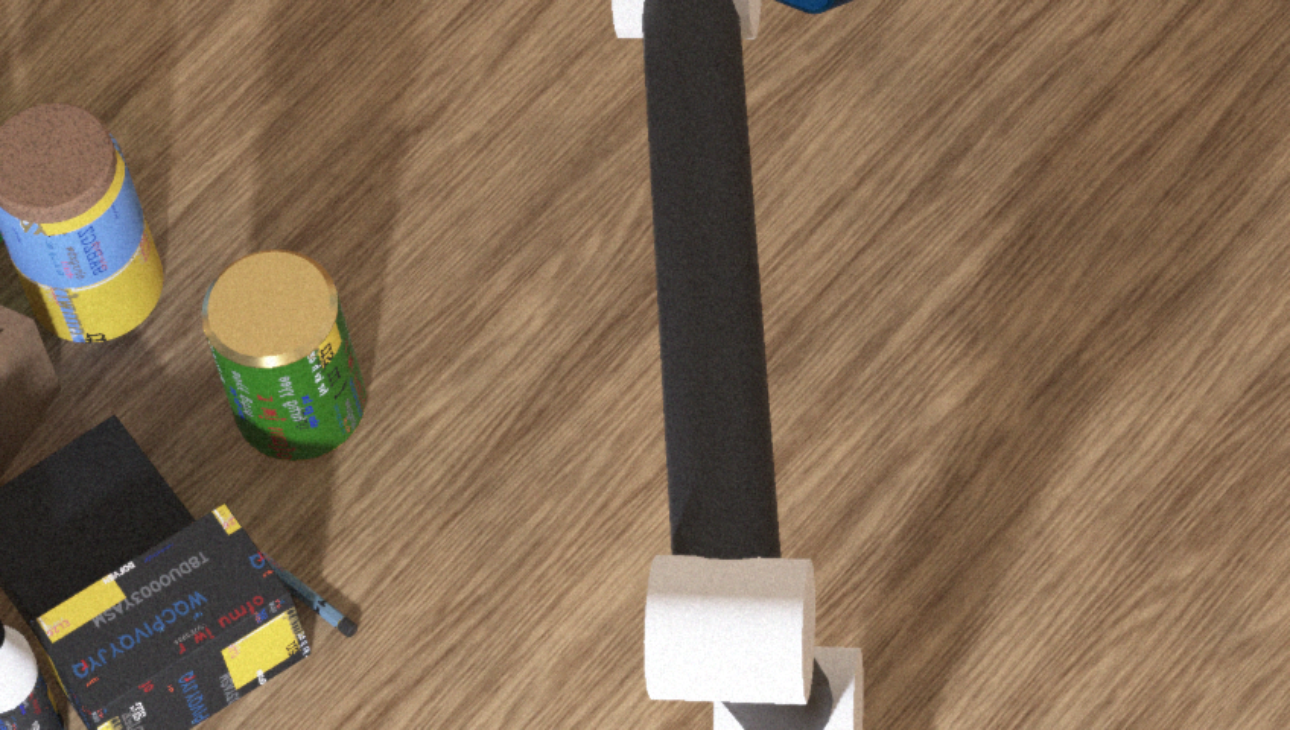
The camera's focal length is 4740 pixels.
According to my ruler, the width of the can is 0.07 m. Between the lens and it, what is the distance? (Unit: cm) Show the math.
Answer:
True size = 7.0 cm (your figure)
Edge pixels: (221, 376), (348, 334)
Size in the image = √((348 − 221)² + (376 − 334)²) = 134 px
Depth = focal length × true size / size in the image = 4740 × 7.0 / 134 = 247.6 cm
